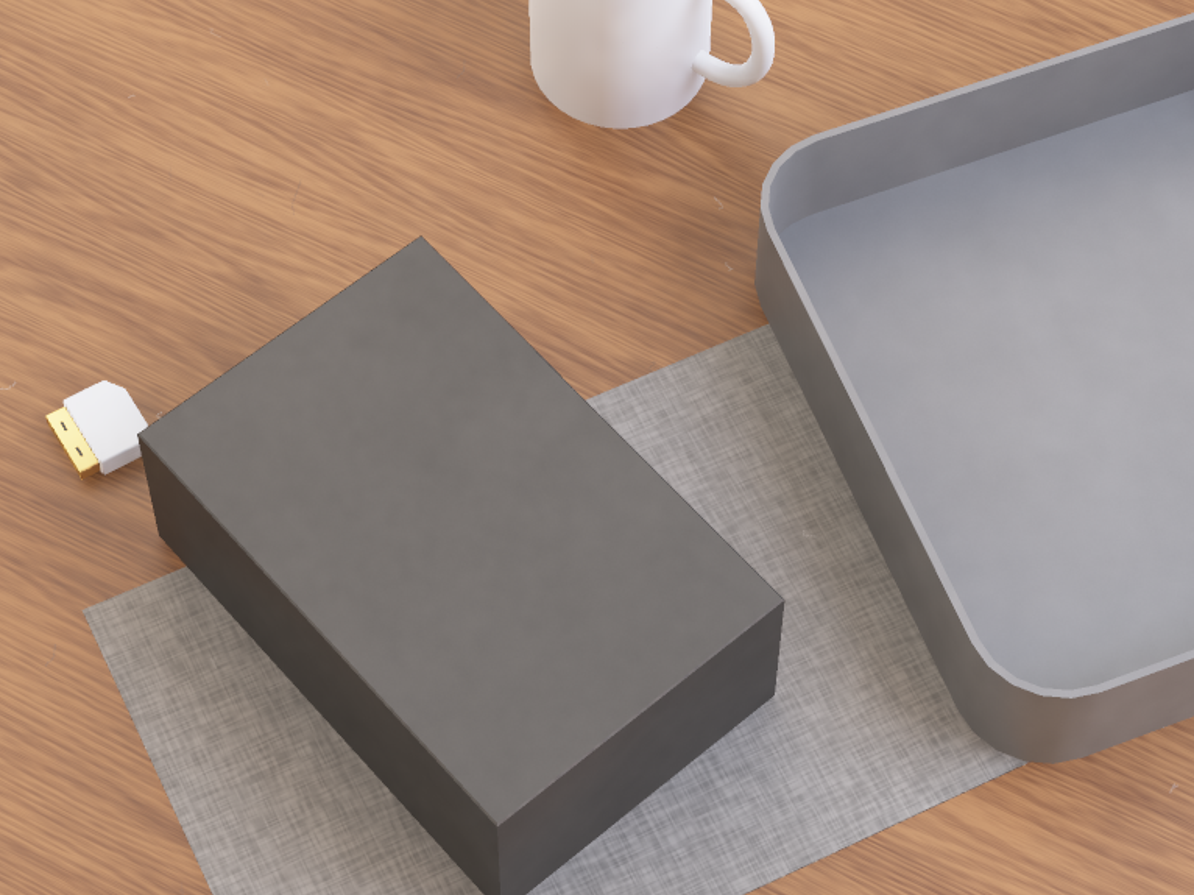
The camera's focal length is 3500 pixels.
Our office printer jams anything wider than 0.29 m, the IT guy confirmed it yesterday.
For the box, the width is 0.16 m.
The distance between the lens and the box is 1.33 m.
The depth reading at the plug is 1.45 m.
